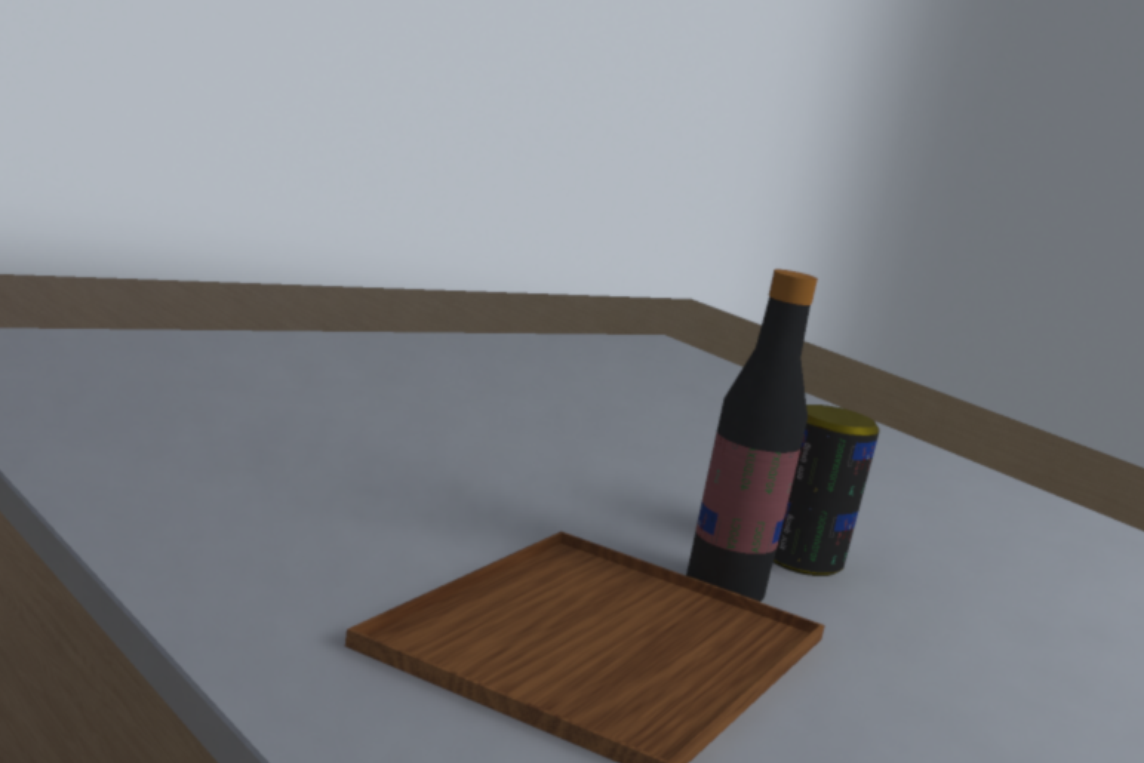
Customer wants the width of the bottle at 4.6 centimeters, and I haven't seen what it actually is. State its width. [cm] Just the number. 5.7
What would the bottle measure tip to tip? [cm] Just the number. 22.2
